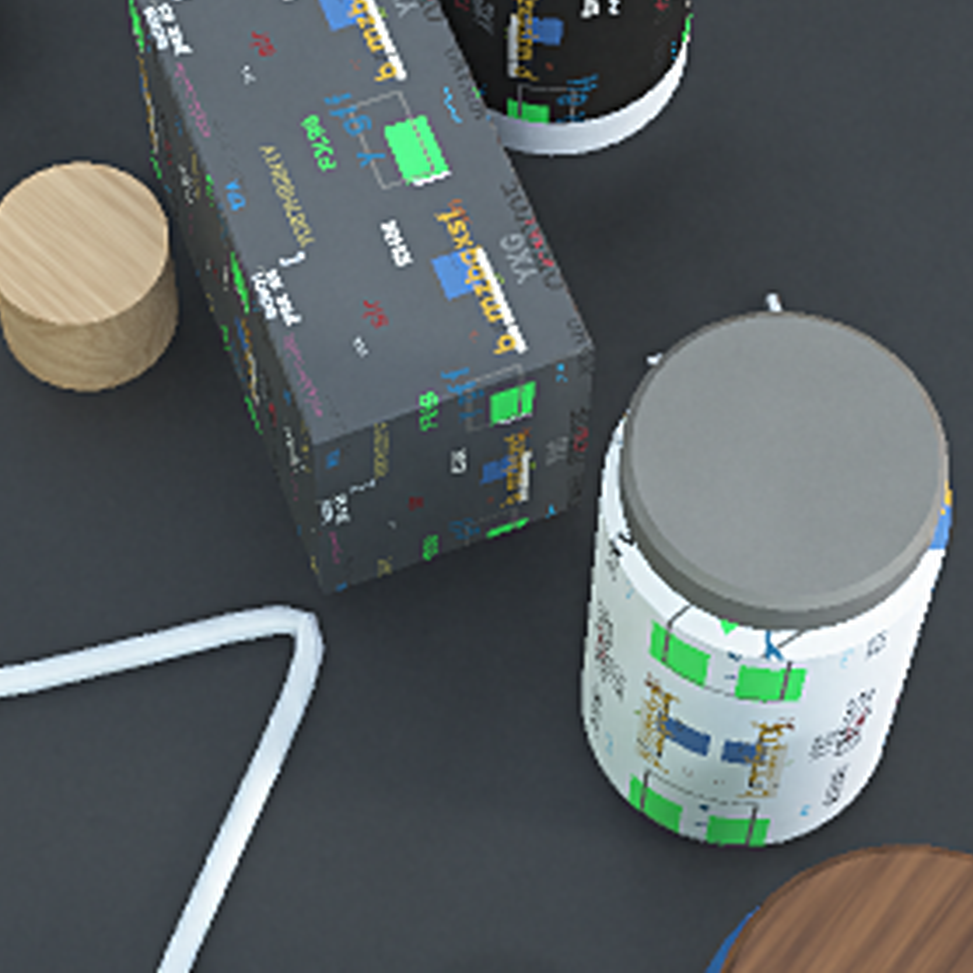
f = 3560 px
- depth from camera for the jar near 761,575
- Approx. 66.2 centimeters.
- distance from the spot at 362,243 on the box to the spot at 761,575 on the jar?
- Approx. 13.5 centimeters.
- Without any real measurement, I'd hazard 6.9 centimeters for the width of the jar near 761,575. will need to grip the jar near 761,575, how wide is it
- Approx. 6.4 centimeters.
